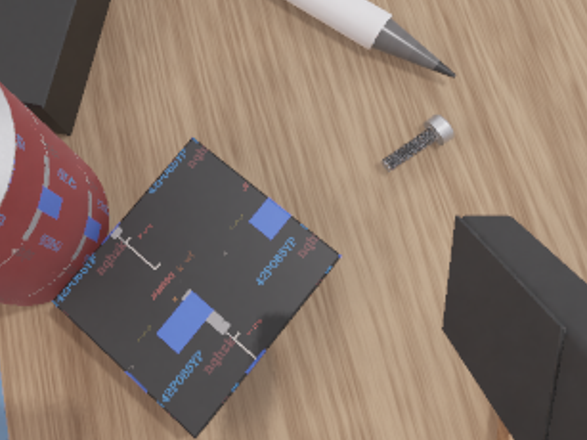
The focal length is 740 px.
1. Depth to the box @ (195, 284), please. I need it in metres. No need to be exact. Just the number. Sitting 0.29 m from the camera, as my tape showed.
0.29
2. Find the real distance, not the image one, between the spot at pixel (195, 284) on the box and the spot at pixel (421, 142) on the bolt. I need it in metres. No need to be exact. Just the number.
0.11
